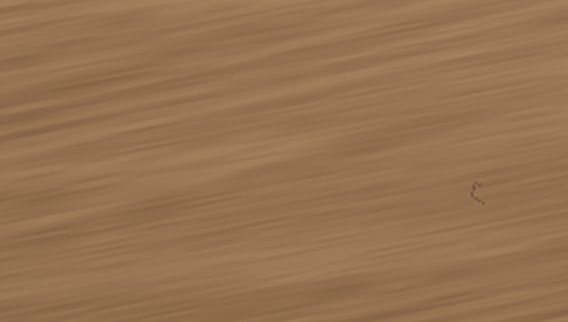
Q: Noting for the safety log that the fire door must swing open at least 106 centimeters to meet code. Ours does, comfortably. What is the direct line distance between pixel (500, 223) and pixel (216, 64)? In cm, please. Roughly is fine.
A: 5
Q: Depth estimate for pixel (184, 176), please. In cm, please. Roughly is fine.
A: 17
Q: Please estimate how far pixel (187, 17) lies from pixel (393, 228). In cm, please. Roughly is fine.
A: 5
